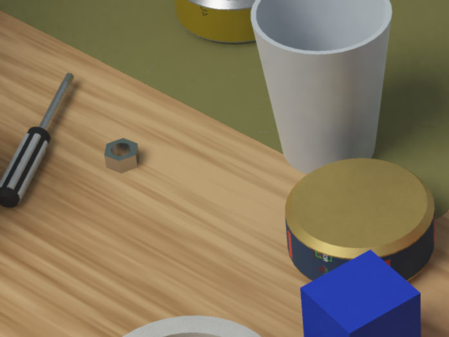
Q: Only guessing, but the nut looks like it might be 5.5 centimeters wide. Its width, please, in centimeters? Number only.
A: 2.1
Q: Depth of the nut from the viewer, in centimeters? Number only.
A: 101.5
